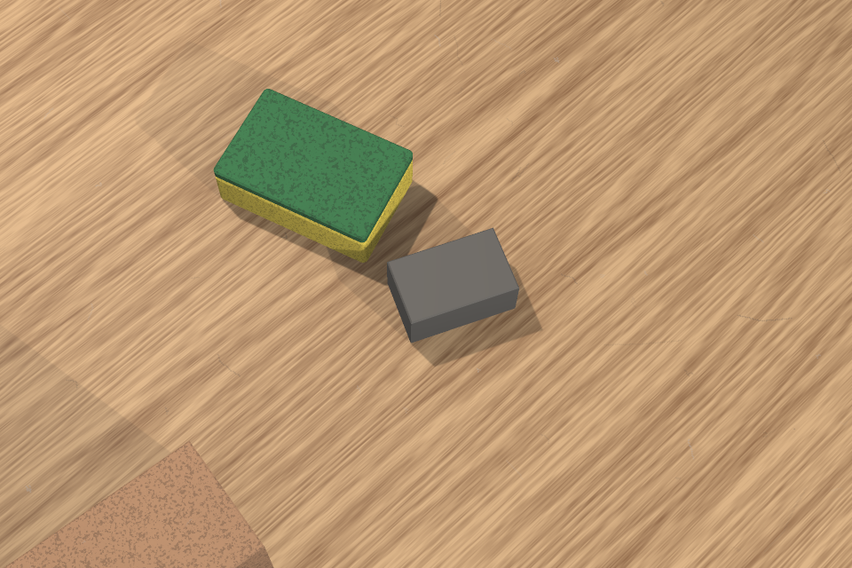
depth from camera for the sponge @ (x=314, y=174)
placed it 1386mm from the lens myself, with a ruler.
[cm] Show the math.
Distance = 138.6 cm (from the question)
So the depth is 138.6 cm.
